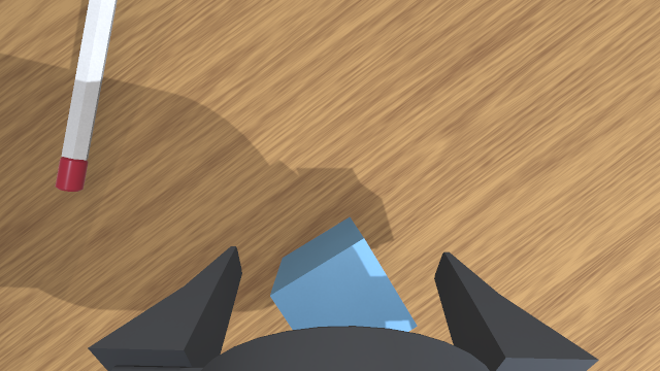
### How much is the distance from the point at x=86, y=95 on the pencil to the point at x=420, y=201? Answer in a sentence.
It comes to 156 millimeters.

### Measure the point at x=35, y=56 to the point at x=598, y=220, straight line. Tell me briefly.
roughly 281 millimeters

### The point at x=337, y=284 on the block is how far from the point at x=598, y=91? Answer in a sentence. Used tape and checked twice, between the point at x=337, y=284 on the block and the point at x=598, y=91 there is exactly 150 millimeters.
It's 150 millimeters, as stated.

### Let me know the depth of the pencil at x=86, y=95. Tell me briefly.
Depth: 109 millimeters.

